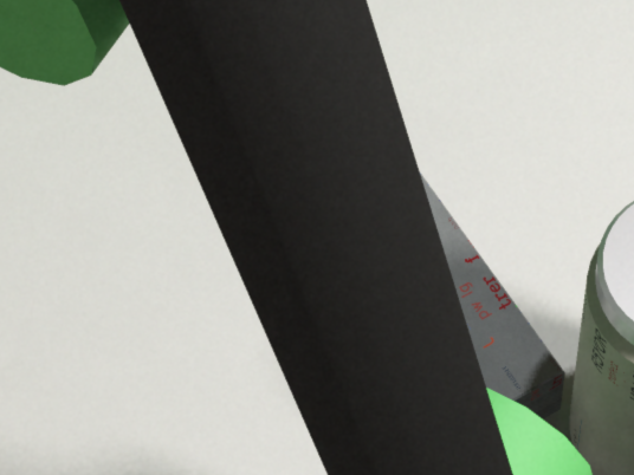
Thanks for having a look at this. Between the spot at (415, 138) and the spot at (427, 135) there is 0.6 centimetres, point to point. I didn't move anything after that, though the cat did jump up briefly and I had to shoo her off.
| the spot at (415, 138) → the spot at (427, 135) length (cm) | 0.6 |
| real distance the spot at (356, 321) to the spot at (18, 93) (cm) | 48.2 |
